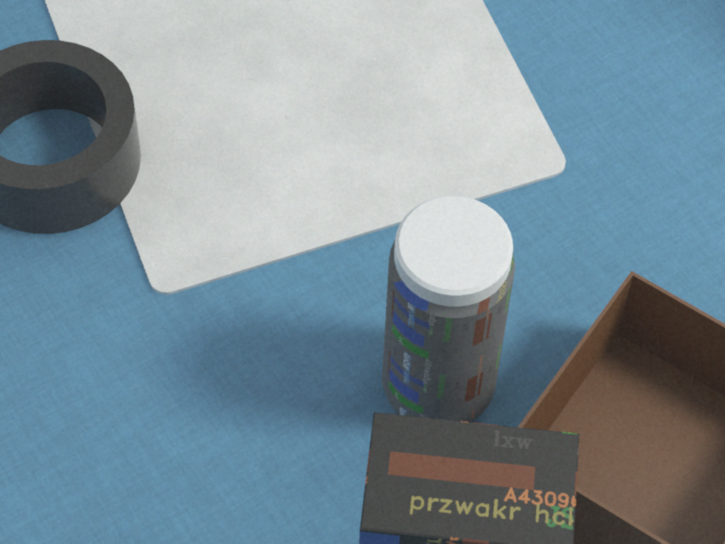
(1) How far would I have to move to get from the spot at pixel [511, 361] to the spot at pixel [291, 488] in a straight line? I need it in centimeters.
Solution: Roughly 15 cm in a straight line.
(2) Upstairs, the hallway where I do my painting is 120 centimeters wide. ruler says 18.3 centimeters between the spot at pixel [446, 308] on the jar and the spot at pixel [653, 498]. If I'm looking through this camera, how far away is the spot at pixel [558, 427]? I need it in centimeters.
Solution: It's 107.9 cm away.
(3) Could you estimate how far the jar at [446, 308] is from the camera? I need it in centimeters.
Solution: The camera is 96.8 cm from the jar at [446, 308].
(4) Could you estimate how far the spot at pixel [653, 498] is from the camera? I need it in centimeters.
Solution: 105.7 cm from the camera.
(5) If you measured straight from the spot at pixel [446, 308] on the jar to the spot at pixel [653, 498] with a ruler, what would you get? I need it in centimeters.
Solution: That's given as 18.3 cm.
